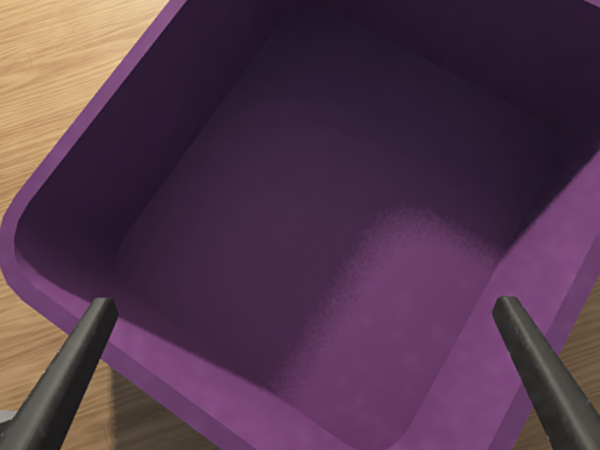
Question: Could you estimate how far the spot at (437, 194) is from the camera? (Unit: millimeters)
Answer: I'd estimate 252 mm.

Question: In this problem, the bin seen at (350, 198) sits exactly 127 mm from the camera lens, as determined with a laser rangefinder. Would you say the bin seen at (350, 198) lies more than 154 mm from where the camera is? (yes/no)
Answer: No.

